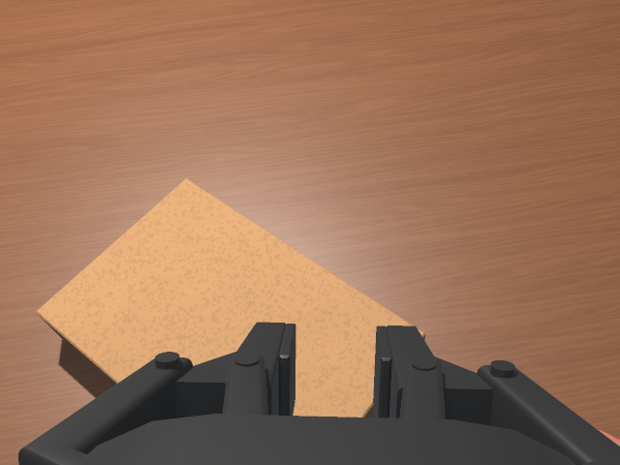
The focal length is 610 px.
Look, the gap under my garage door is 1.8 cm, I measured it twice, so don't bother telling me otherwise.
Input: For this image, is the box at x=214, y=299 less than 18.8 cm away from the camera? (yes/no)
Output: No
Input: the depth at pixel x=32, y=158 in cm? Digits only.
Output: 40.6
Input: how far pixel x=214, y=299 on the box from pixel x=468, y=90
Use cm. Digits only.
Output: 22.9
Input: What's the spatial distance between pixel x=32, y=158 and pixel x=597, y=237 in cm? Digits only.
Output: 35.2
